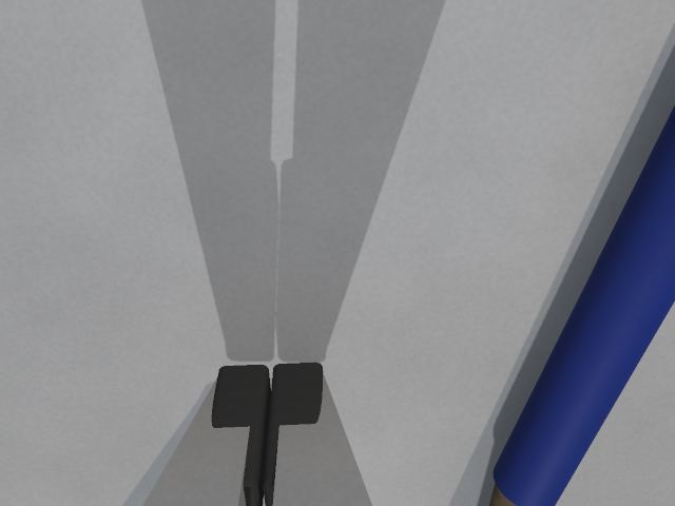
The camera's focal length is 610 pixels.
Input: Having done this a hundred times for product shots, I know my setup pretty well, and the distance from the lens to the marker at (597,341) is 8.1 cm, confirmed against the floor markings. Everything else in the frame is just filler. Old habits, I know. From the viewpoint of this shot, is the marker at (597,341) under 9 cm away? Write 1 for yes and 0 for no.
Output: 1
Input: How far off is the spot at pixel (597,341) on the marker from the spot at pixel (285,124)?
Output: Around 5 cm.
